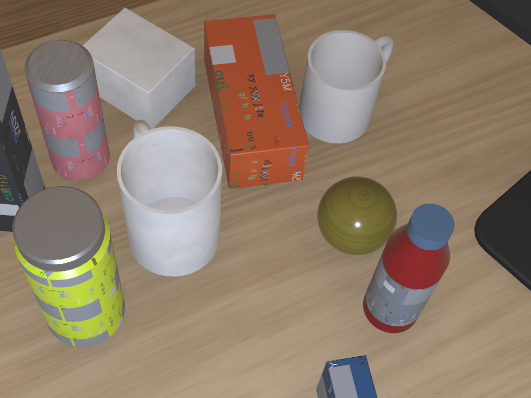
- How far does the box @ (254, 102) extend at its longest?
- 6.4 inches.
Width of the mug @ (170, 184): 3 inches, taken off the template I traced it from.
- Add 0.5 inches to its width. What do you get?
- 3.5 inches.
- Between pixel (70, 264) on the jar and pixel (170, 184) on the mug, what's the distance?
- 7.5 inches.
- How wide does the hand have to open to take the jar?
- 2.5 inches.
